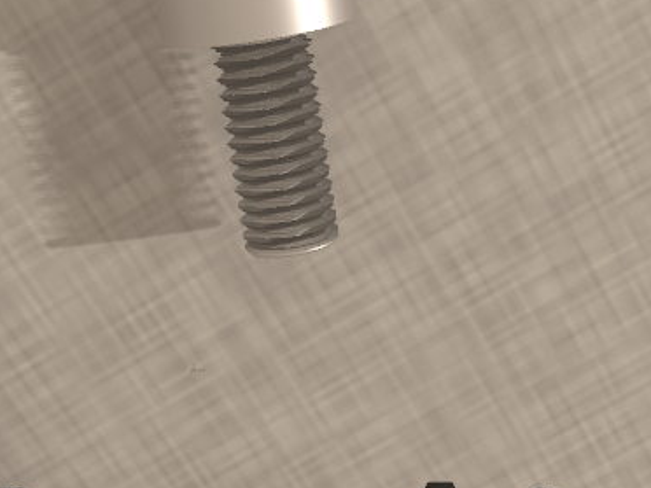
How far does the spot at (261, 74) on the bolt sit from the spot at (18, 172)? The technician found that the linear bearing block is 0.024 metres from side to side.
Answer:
0.05 metres
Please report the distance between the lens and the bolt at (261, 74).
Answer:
0.172 metres
